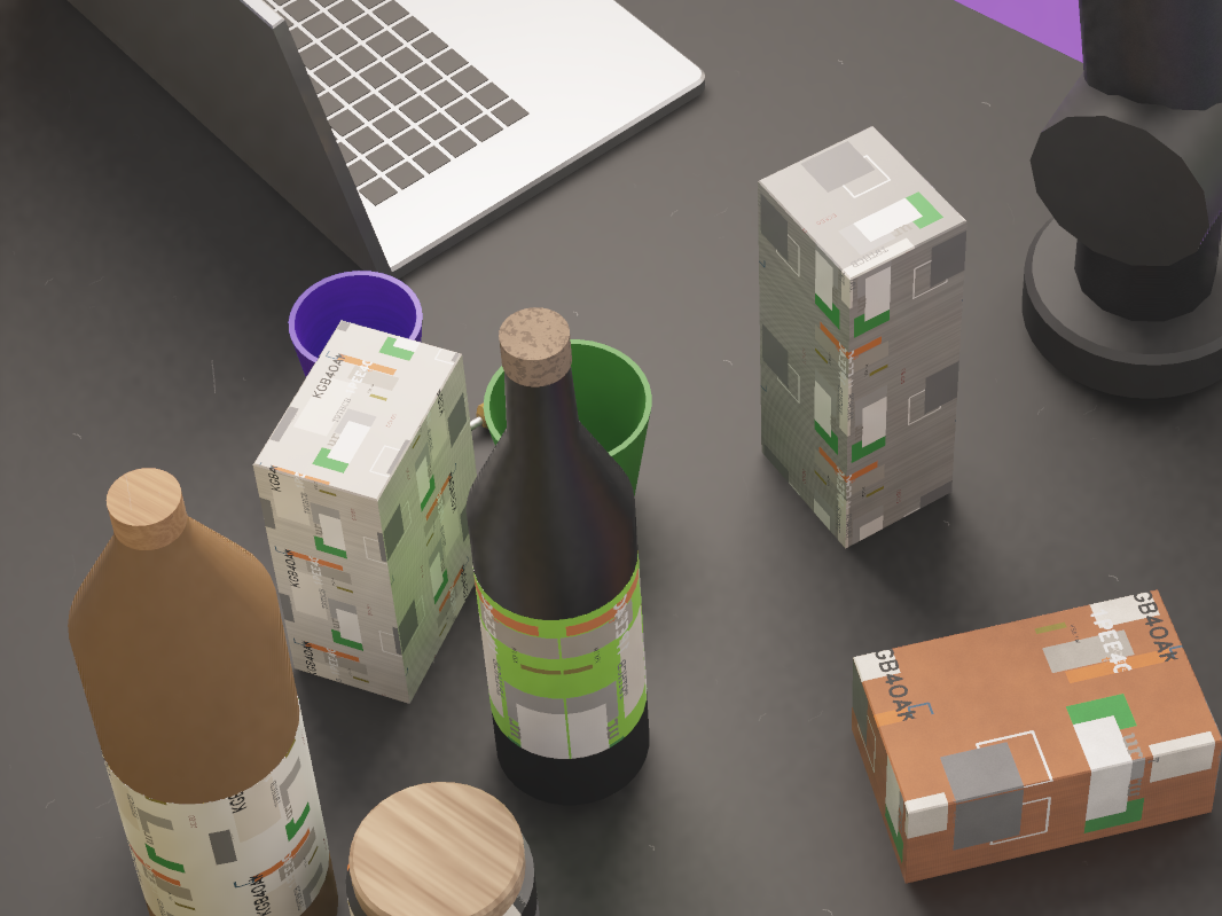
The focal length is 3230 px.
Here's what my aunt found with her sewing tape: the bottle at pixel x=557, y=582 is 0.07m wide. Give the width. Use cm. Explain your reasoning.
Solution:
Actual size ≈ 7.0 cm (your figure)
There's nothing to calculate: the width is 7.0 cm.
